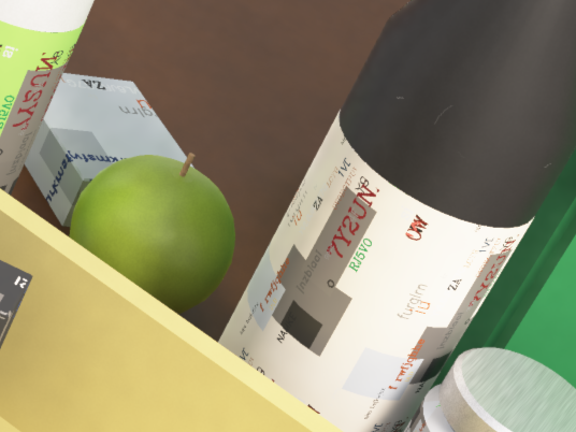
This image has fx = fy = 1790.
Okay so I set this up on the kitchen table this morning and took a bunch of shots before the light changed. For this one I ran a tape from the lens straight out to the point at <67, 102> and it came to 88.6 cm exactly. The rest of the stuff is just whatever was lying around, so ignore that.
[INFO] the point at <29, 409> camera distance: 69.6 cm
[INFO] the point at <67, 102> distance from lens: 88.6 cm
